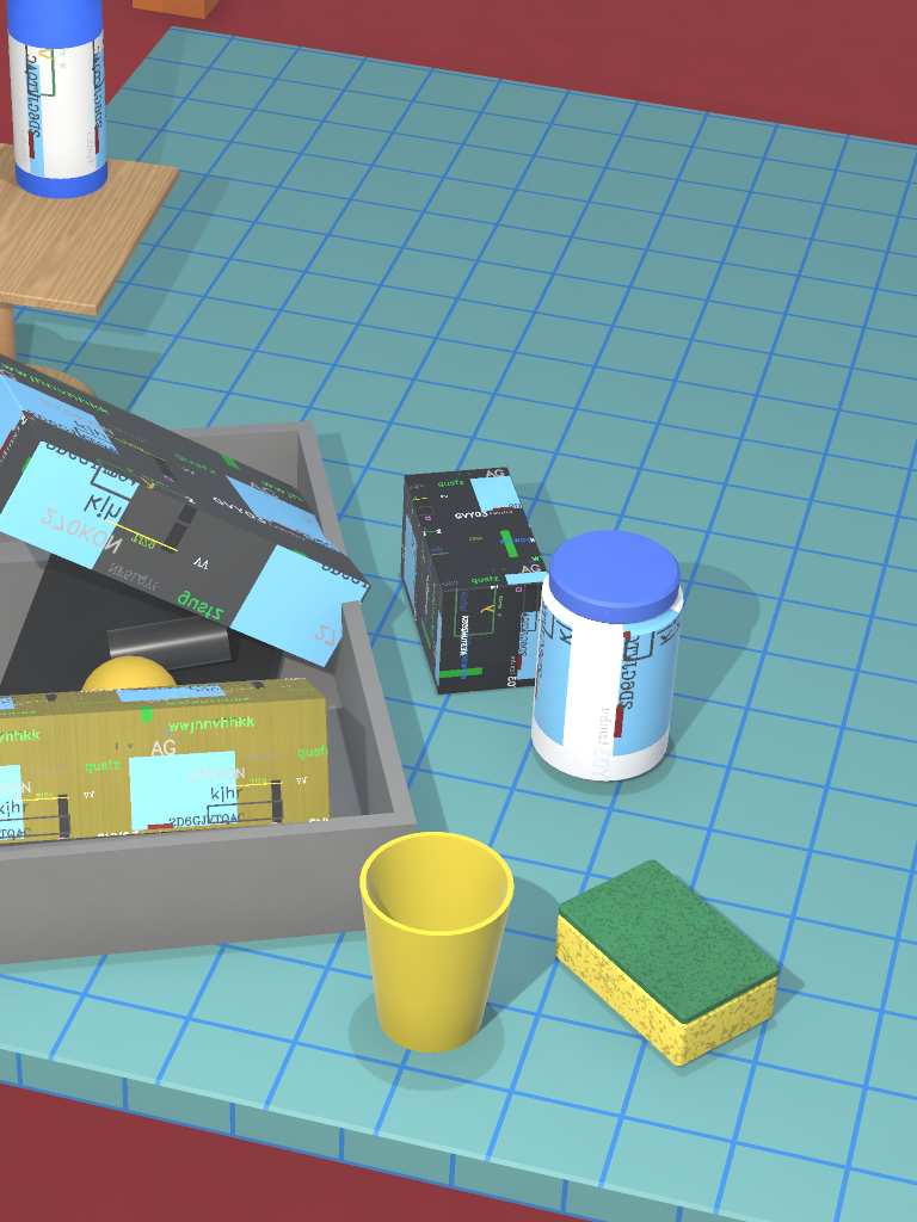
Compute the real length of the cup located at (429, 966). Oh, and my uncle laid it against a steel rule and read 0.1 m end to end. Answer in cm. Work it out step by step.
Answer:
Actual span ≈ 10.0 cm (as stated)
There's nothing to calculate: the length is 10.0 cm.
